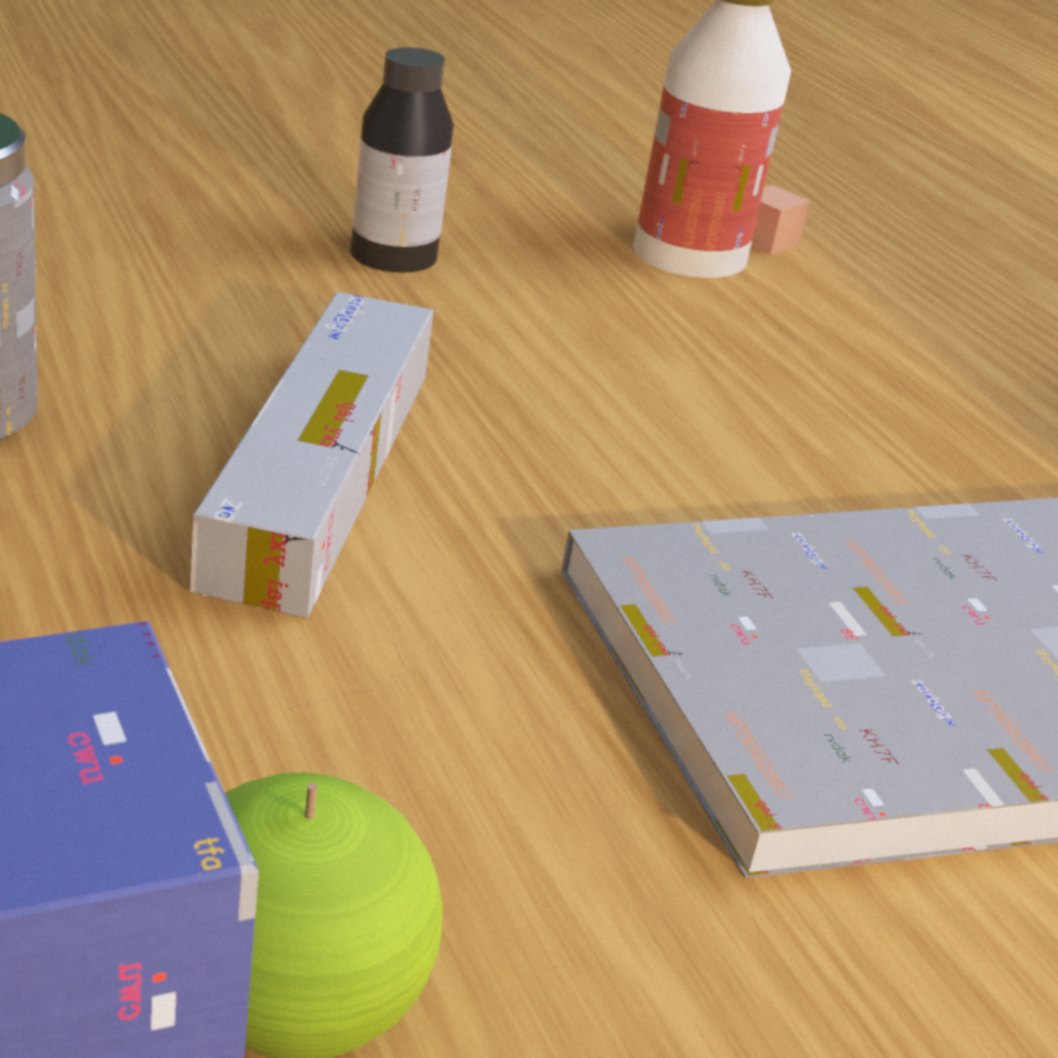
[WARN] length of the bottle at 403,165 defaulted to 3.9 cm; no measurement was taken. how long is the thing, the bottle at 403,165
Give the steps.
Distance ≈ 87.4 cm
Endpoints: (393, 272), (415, 48)
Size in pixels = √((415 − 393)² + (272 − 48)²) = 225 px
Focal length ≈ 1720 px
Real size = distance × size in pixels ÷ focal length = 87.4 × 225 ÷ 1720 = 11.4 cm
